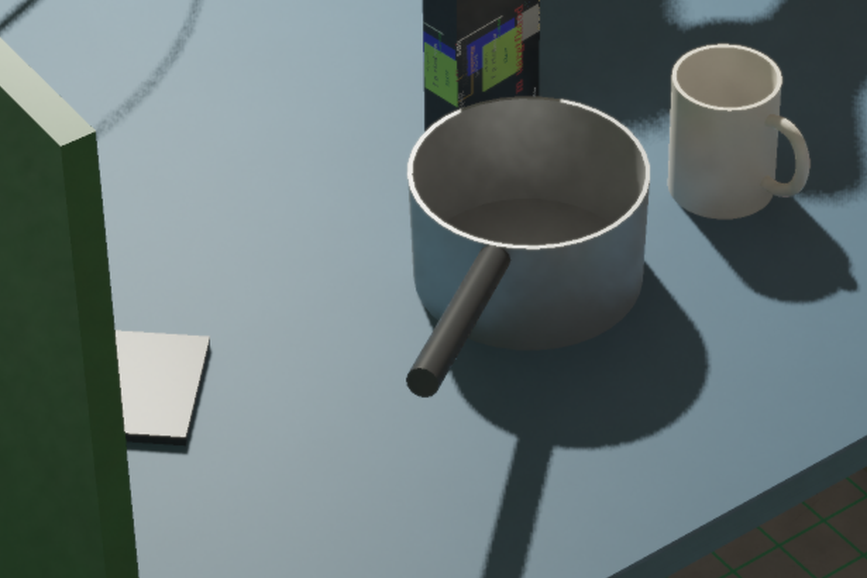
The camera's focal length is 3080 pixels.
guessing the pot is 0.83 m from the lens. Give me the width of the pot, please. 0.16 m
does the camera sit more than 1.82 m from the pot yep
